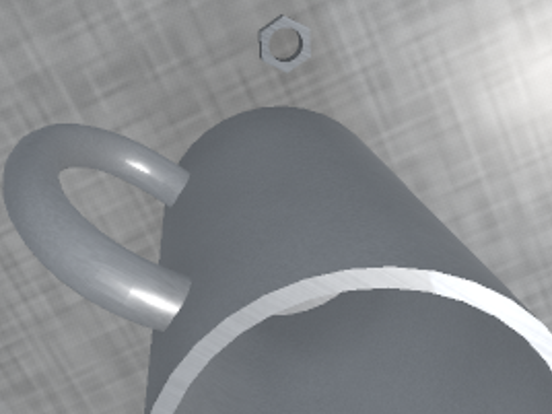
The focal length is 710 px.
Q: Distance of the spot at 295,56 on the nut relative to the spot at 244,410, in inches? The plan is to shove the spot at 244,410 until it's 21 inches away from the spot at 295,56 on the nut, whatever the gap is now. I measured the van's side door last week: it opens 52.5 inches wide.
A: 3.6 inches
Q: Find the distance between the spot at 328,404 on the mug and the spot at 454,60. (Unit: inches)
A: 3.9 inches
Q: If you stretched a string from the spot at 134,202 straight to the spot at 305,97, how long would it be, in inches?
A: 2.2 inches
